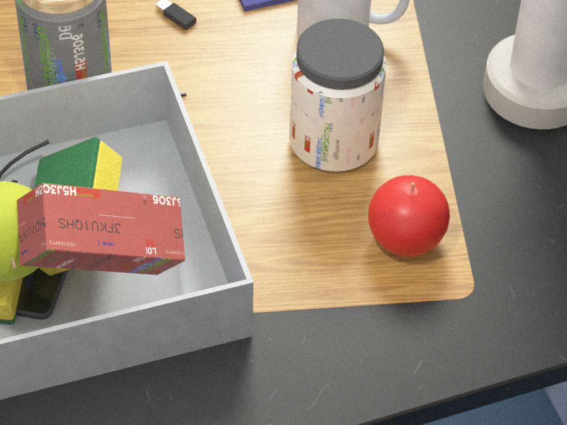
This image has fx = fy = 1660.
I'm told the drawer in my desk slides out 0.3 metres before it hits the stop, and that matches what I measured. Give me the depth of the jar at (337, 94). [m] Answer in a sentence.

It's 1.4 metres away.

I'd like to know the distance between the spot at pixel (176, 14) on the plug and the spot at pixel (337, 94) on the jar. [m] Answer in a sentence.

That's roughly 0.3 metres.

